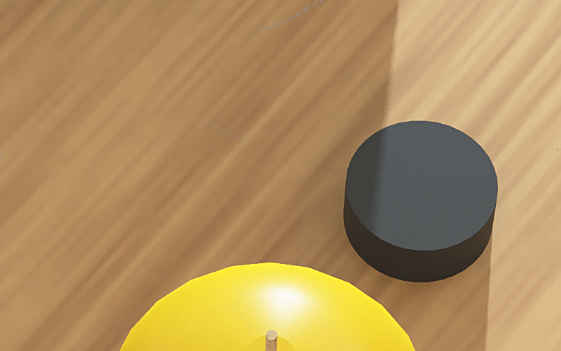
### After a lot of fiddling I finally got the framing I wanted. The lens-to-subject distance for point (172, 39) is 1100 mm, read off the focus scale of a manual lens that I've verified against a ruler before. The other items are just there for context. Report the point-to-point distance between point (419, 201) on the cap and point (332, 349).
About 121 mm

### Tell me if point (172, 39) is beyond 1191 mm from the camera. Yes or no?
No

